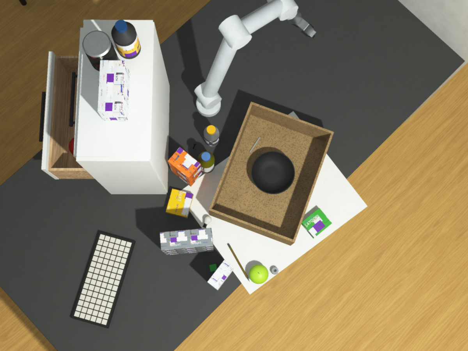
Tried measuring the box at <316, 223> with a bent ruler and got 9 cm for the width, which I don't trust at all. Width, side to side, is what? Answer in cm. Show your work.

Depth ≈ 204.5 cm
Endpoints: (307, 230), (325, 215)
Apparent size = √((325 − 307)² + (230 − 215)²) = 23 px
Focal length ≈ 600 px
Physical size = depth × apparent size ÷ focal length = 204.5 × 23 ÷ 600 = 7.8 cm
